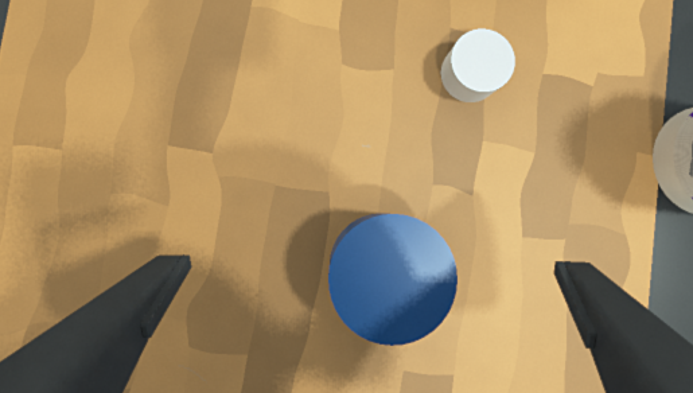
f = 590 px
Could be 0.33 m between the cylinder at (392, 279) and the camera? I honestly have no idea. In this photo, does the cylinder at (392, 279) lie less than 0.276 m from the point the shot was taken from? Yep
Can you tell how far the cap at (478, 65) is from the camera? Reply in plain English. The depth is 0.215 m.
